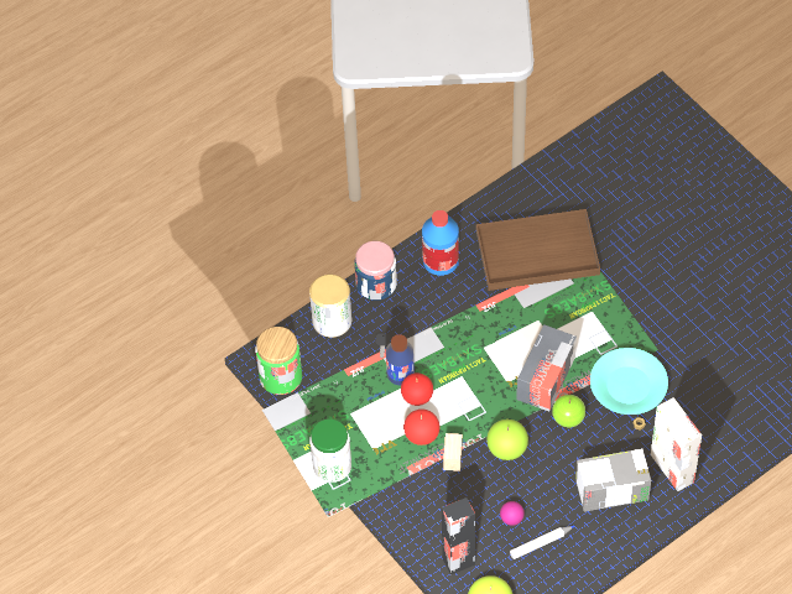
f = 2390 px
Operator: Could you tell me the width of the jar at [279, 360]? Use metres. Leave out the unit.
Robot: 0.08
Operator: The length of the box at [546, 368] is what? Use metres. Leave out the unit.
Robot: 0.14
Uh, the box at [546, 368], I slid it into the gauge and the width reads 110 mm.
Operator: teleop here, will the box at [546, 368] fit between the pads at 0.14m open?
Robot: yes
